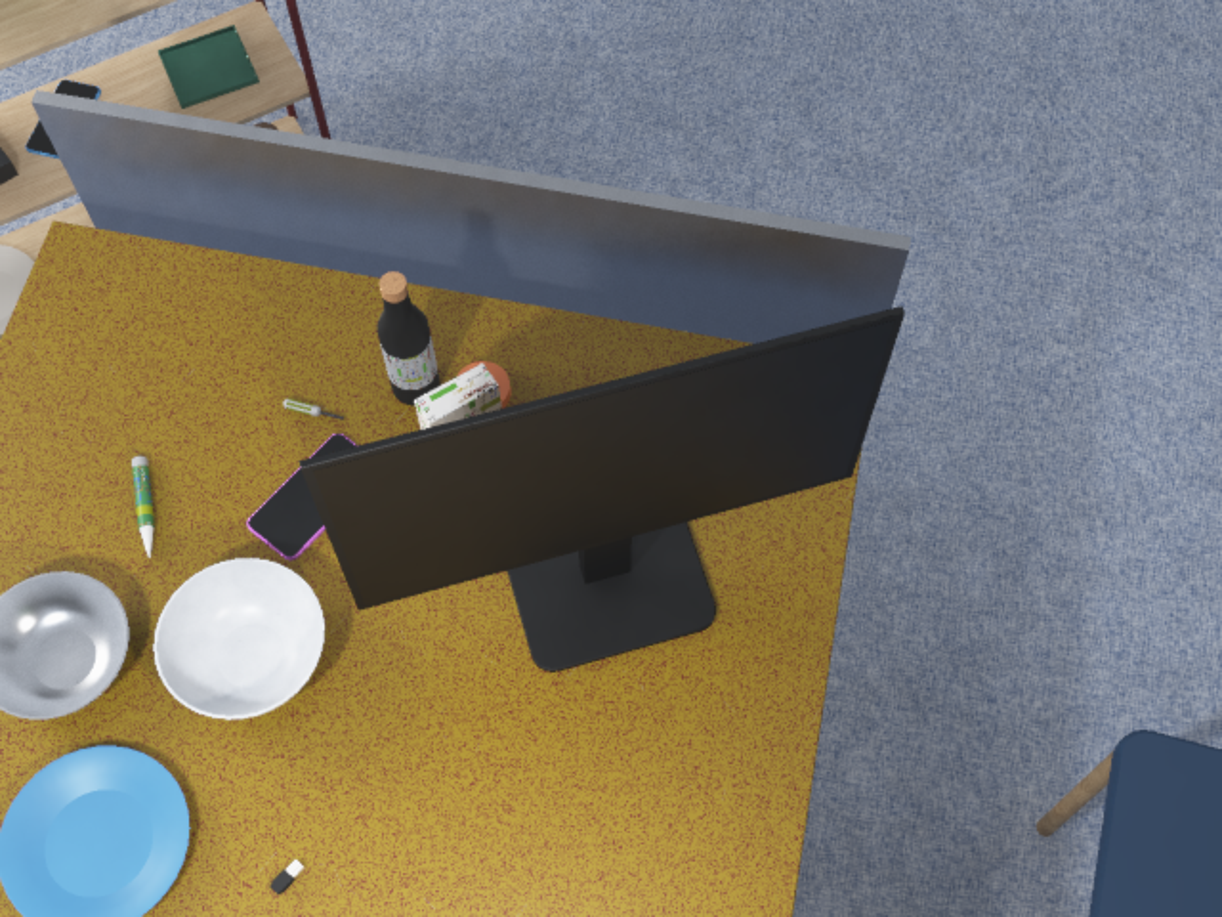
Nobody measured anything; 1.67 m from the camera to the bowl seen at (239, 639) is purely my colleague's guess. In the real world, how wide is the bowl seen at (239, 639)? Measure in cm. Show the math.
Depth ≈ 172.9 cm
Edge pixels: (155, 639), (323, 639)
Apparent size = 323 - 155 = 168 px
Focal length ≈ 1550 px
Physical size = depth × apparent size / focal length = 172.9 × 168 / 1550 = 18.7 cm
